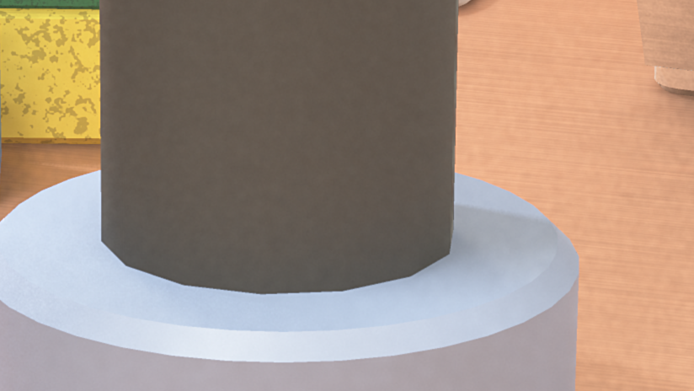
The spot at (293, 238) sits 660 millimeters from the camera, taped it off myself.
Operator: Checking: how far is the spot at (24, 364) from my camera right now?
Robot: Roughly 666 millimeters.
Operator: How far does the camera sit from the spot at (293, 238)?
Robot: 660 millimeters.
